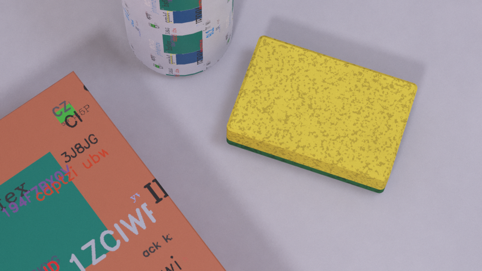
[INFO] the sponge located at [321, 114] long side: 0.099m
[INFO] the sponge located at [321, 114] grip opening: 0.069m
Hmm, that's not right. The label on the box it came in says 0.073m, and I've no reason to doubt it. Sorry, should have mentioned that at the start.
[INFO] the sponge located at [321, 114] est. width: 0.073m
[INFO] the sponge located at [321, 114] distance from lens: 0.835m
